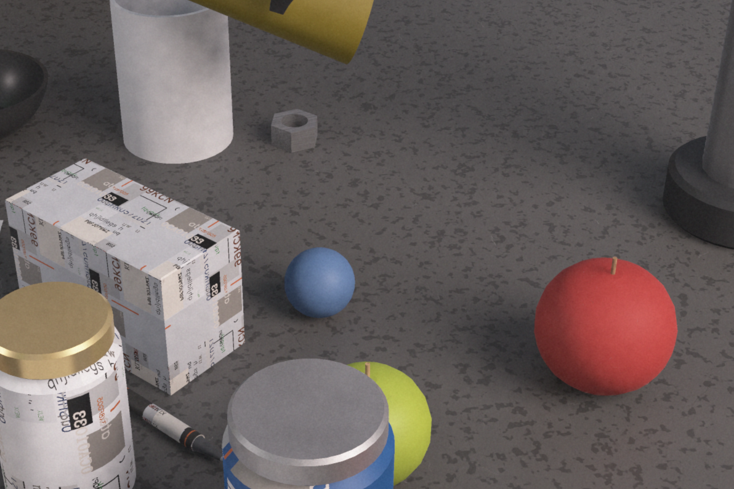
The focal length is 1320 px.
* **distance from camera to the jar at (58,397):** 0.61 m
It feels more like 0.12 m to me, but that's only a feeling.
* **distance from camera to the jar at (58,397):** 0.61 m
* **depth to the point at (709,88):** 1.07 m
